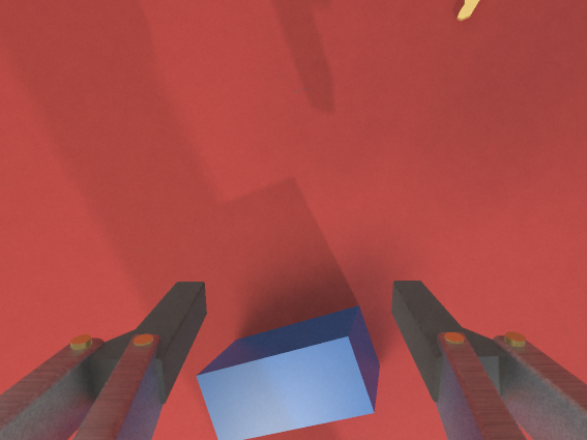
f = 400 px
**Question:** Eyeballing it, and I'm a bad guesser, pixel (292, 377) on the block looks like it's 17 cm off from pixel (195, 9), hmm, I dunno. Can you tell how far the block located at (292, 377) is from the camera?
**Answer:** About 16.6 cm.

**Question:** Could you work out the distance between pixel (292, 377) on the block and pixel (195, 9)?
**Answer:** It's about 18.8 cm.

